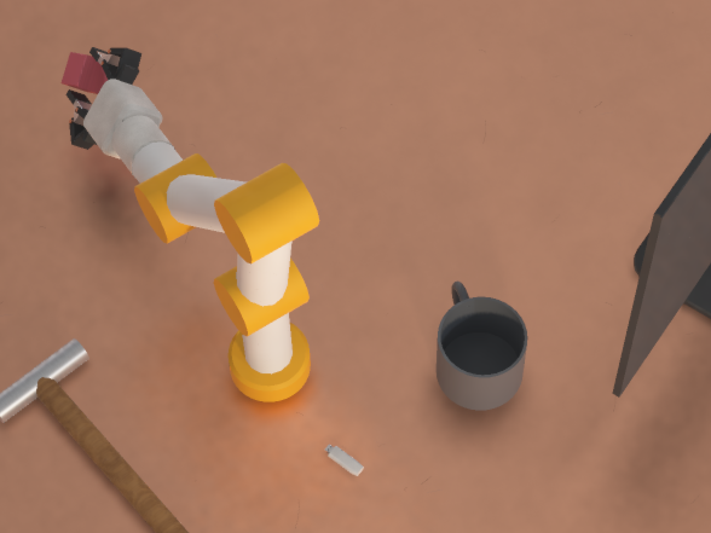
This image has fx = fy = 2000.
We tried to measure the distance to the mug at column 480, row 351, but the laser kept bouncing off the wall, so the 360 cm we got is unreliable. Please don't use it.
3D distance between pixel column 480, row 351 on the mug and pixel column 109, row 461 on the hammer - 40 cm
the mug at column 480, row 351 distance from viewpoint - 211 cm
